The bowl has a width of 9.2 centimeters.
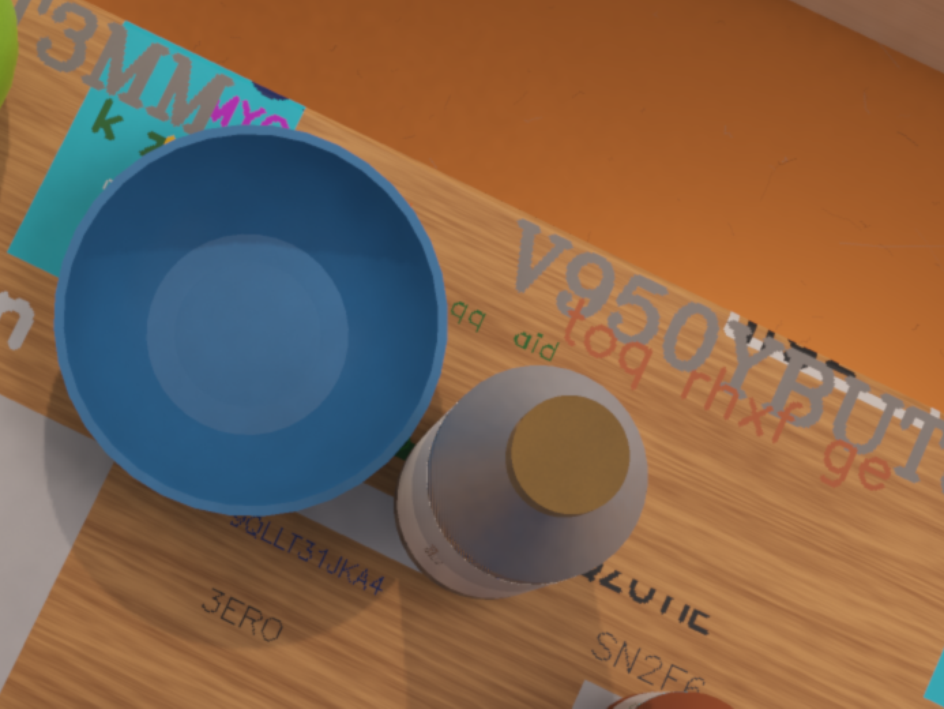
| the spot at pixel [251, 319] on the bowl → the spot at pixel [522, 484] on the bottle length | 15.8 centimeters |
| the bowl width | 9.2 centimeters |
